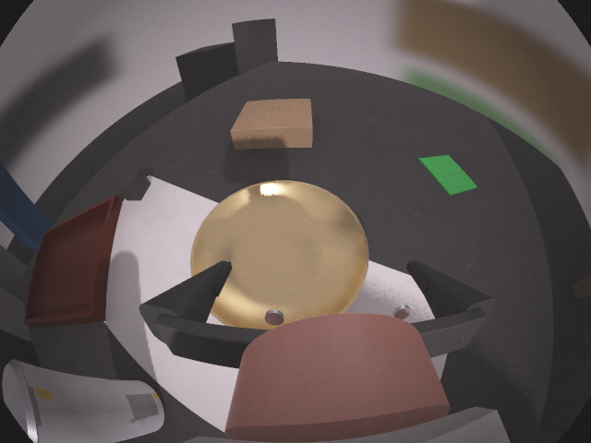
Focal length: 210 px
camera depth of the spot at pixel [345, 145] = 31.1 centimeters.
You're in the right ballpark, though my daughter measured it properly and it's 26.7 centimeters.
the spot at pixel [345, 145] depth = 26.7 centimeters.
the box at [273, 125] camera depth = 24.5 centimeters.
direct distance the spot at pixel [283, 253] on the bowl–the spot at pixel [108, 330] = 18.8 centimeters.
